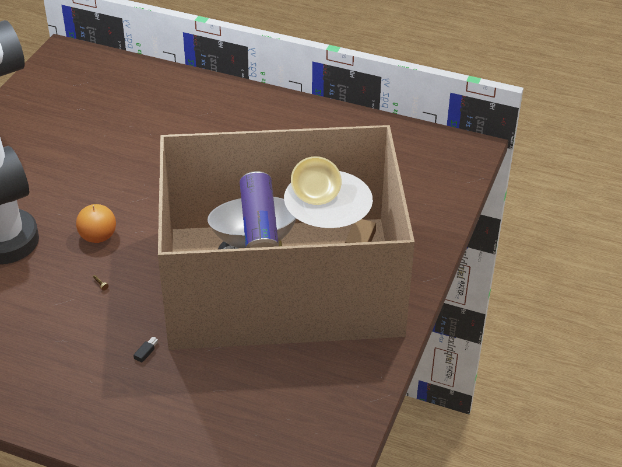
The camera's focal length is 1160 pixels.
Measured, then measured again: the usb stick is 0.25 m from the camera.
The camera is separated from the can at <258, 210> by 1.87 m.
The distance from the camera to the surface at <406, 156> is 2.32 m.
